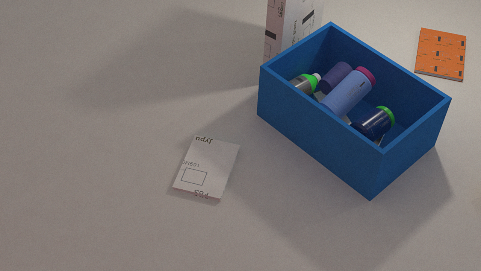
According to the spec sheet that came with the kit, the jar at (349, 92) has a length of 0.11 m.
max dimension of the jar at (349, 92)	0.11 m
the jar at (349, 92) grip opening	0.05 m
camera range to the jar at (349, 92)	1.29 m
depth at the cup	1.35 m
